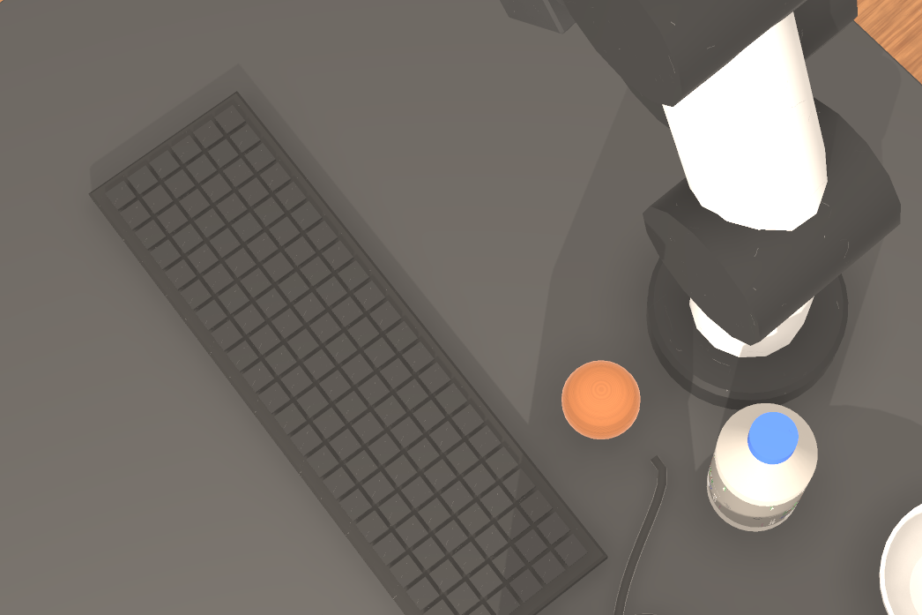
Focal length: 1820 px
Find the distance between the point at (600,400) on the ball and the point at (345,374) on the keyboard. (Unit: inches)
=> 7.2 in
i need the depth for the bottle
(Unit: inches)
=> 44.2 in
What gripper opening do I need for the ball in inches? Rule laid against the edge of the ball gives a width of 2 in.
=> 2 in
